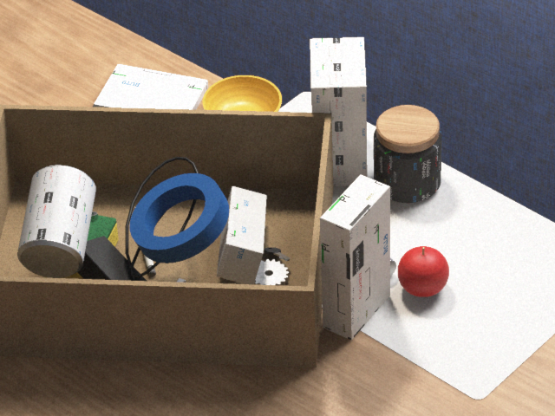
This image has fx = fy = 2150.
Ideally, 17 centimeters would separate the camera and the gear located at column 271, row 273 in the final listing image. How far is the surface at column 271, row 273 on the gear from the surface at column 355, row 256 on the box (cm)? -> 18
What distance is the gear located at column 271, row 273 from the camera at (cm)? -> 251
